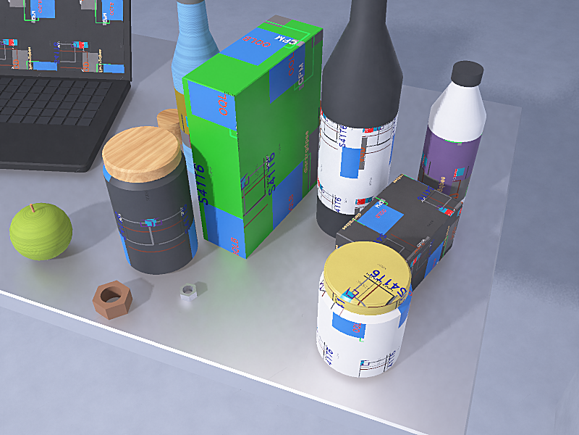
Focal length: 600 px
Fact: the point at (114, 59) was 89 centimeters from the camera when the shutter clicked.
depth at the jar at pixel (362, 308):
48 centimeters.
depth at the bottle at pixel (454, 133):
62 centimeters.
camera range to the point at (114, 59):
89 centimeters.
